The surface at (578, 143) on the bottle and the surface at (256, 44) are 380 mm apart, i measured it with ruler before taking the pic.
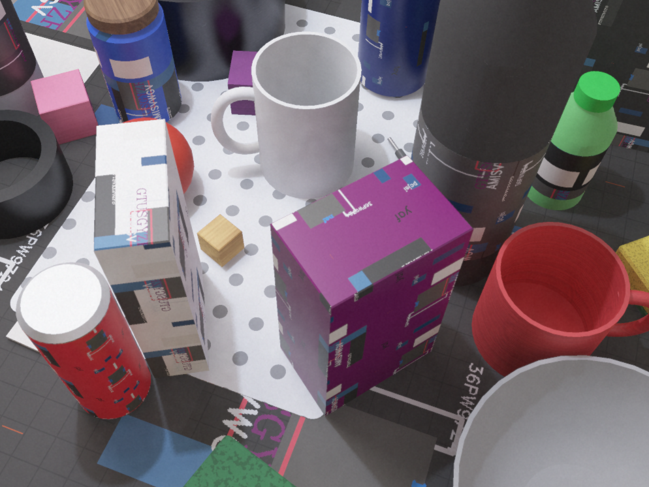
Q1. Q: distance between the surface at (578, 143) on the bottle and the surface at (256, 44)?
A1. That's given as 380 mm.

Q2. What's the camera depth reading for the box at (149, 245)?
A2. The depth is 455 mm.

